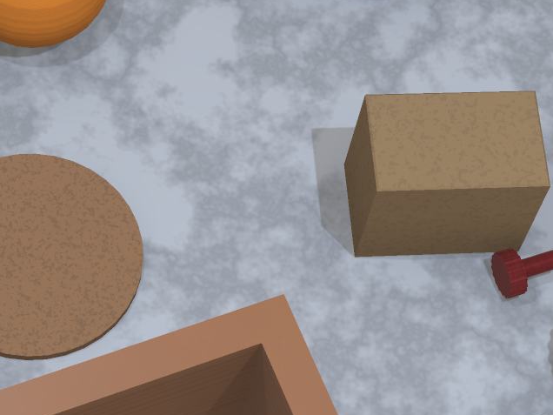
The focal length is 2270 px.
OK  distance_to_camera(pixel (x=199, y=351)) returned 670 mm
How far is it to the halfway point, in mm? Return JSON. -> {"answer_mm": 335}
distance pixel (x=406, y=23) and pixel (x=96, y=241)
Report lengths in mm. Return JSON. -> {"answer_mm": 175}
